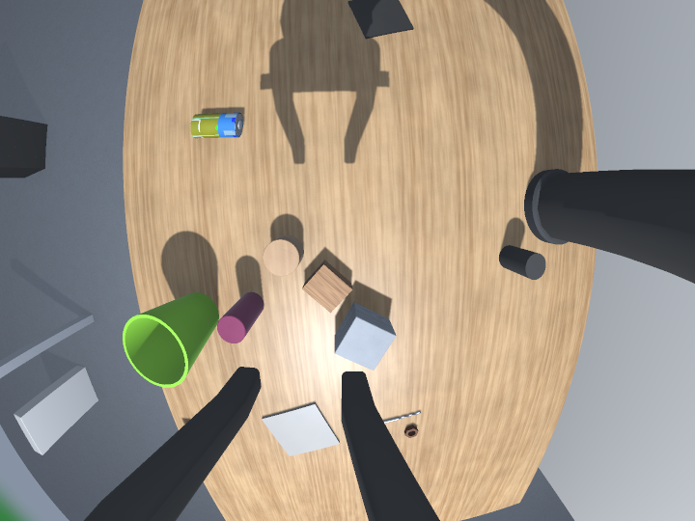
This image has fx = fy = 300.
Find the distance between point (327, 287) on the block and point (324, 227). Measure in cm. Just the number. 6.1
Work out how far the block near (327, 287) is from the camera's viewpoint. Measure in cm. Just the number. 28.8
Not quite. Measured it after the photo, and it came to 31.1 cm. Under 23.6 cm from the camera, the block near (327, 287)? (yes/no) no
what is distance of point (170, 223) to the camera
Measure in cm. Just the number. 31.8
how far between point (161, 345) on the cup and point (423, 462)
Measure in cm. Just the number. 42.1
